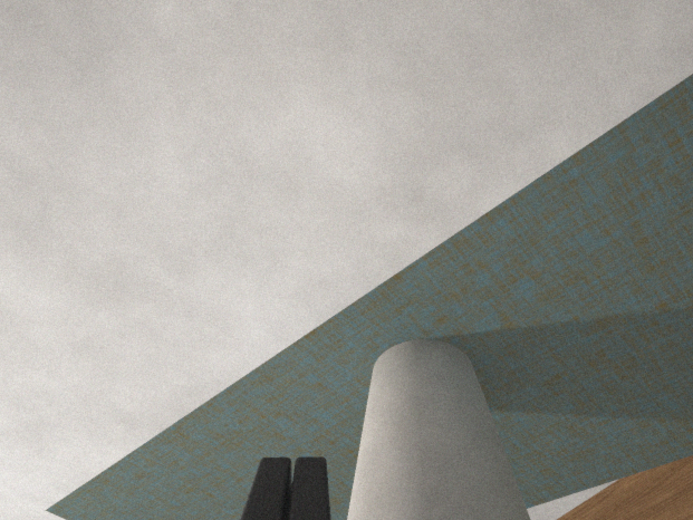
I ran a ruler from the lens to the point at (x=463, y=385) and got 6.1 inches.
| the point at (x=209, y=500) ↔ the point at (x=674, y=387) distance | 9.8 inches. |
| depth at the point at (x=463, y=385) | 6.1 inches. |
